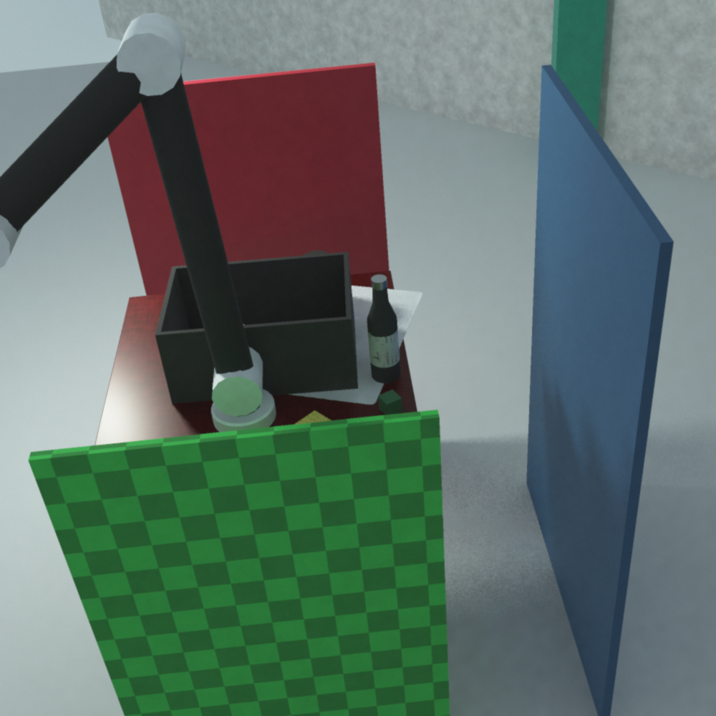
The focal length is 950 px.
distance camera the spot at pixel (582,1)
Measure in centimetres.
402

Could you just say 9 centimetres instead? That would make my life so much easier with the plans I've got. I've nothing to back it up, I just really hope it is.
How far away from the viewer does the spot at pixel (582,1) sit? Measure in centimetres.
402

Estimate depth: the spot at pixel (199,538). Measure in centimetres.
163

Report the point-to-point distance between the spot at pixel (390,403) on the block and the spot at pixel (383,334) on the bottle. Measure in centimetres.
14

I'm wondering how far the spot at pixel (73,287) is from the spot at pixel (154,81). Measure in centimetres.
258

